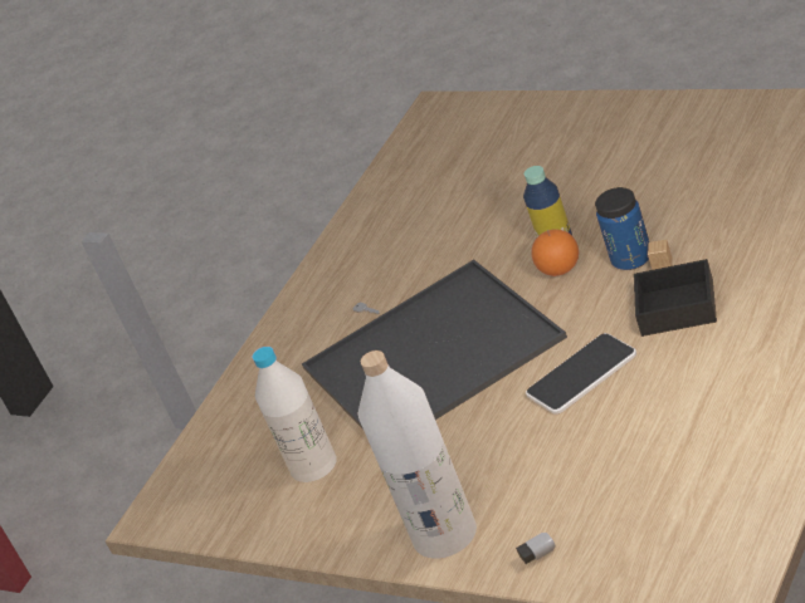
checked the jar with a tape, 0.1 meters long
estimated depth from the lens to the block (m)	2.28
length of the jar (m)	0.1
